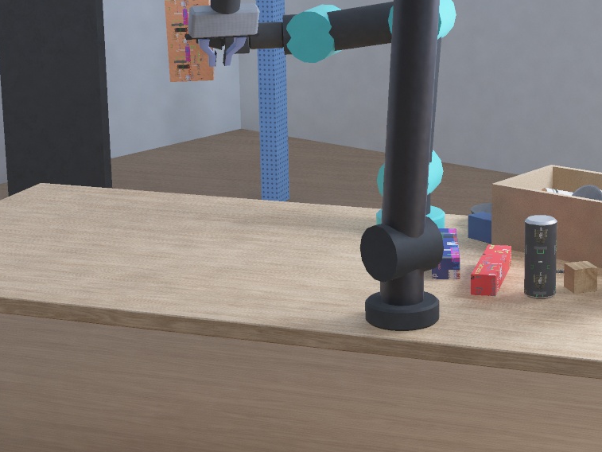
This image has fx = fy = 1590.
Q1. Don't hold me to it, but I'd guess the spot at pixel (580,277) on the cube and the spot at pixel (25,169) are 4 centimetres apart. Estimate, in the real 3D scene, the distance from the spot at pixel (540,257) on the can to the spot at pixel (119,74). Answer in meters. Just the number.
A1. 4.16

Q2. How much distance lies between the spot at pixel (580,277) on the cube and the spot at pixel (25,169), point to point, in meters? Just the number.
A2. 3.54

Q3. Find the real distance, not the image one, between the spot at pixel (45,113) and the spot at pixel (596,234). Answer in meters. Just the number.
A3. 3.34

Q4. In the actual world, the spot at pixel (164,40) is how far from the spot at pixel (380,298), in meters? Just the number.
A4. 4.33

